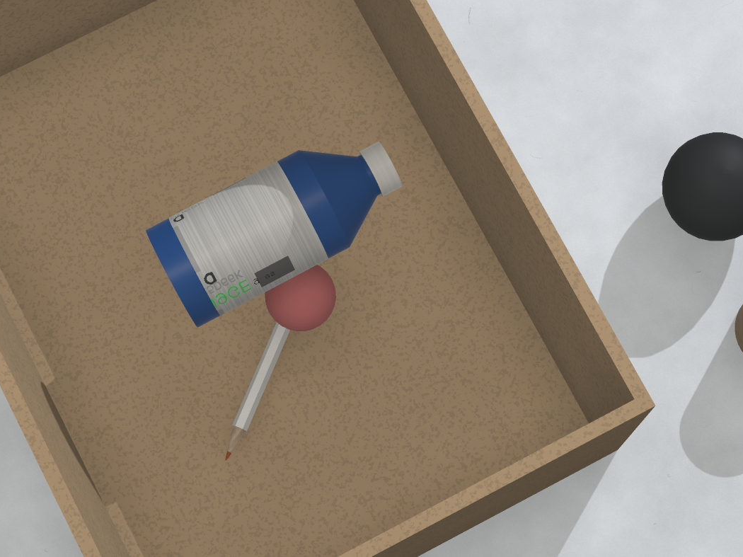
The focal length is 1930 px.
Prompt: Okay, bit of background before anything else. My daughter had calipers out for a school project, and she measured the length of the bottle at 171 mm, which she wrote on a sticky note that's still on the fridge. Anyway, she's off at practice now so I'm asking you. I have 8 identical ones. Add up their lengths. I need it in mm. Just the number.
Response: 1368

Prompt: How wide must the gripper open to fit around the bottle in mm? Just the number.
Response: 74

